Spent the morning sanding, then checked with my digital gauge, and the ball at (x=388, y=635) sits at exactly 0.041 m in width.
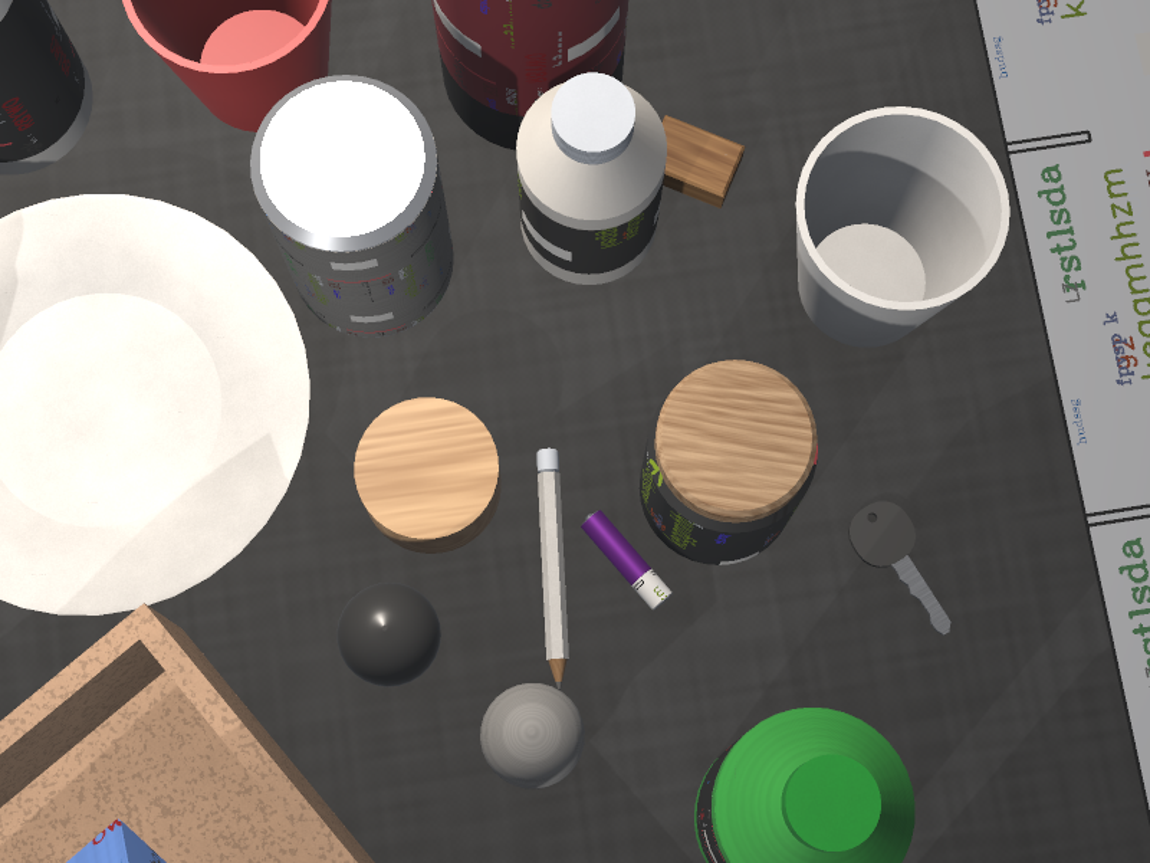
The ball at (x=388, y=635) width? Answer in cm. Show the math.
True size ≈ 4.1 cm (from the question)
Answer: 4.1 cm
